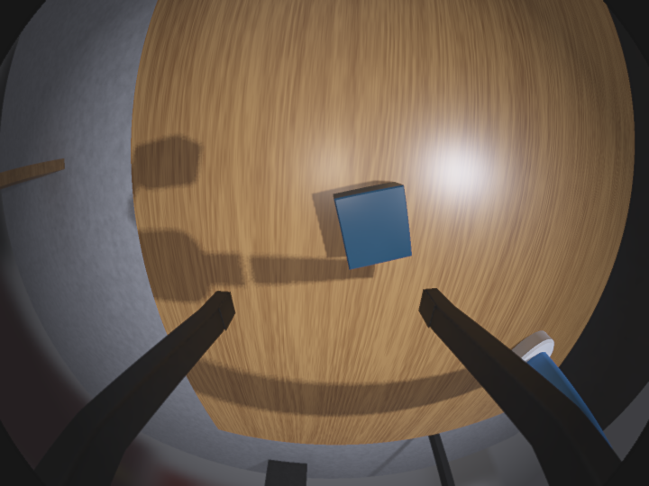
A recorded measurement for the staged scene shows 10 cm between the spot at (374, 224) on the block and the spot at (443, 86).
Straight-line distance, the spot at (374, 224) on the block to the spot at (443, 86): 10 cm.
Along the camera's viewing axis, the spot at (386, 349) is 18 cm out.
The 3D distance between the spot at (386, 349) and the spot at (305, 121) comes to 18 cm.
